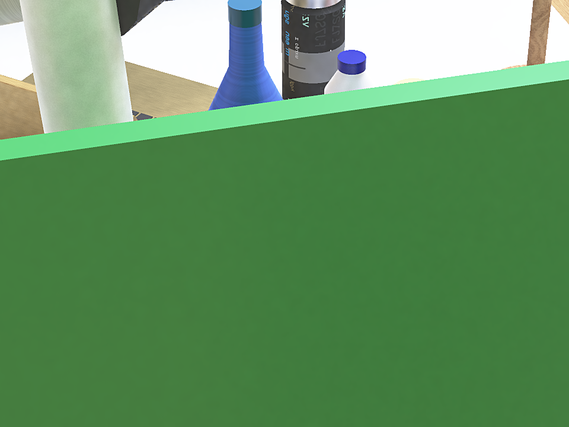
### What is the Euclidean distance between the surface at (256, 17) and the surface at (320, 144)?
About 485 mm apart.

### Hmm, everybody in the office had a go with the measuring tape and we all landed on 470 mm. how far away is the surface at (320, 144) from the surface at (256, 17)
I get 470 mm.

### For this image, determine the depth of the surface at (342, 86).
The camera is 1477 mm from the surface at (342, 86).

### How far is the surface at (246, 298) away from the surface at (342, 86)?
It comes to 684 mm.

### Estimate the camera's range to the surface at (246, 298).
The depth is 821 mm.

